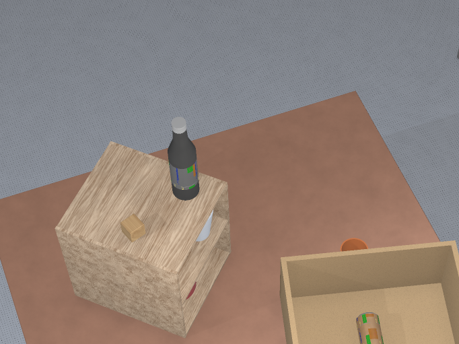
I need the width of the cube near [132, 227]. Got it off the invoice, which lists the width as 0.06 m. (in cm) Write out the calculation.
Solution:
True size = 6.0 cm (as stated)
Answer: 6.0 cm
